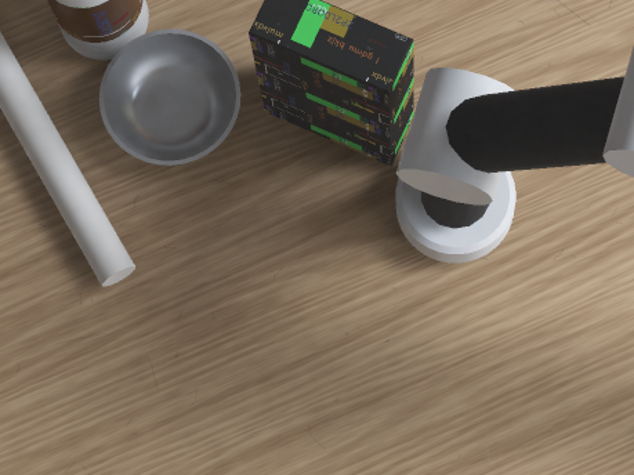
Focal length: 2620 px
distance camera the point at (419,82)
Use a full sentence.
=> Along the camera's viewing axis, the point at (419,82) is 1.74 m out.
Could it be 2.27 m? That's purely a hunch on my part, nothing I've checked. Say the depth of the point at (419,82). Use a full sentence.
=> In camera coordinates, the point at (419,82) has a depth of 1.74 m.
